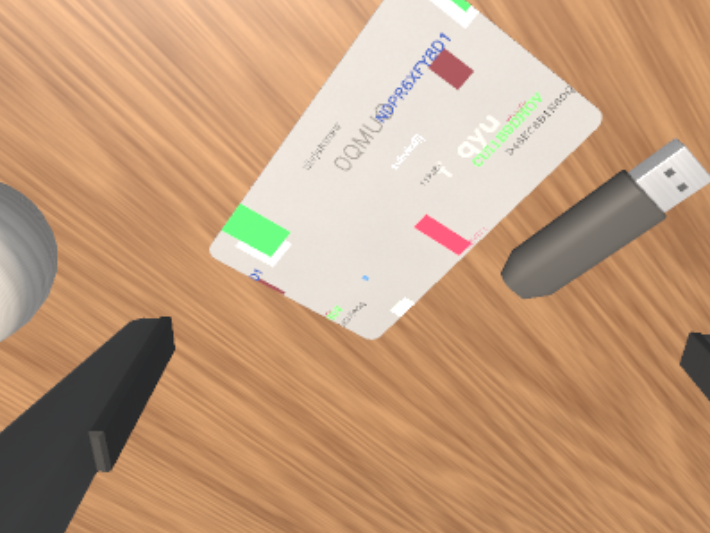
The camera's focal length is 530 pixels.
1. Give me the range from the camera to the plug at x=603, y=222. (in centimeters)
approx. 11.9 cm
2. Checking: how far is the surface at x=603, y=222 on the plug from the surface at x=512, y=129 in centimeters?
approx. 3 cm
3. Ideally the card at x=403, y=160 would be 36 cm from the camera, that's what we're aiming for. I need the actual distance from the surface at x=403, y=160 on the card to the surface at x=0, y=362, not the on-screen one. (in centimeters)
approx. 13.9 cm
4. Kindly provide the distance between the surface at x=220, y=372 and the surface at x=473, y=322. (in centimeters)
approx. 7.8 cm
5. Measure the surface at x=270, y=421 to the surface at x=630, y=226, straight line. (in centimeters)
approx. 12.5 cm
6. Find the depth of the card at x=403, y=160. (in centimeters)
approx. 12 cm
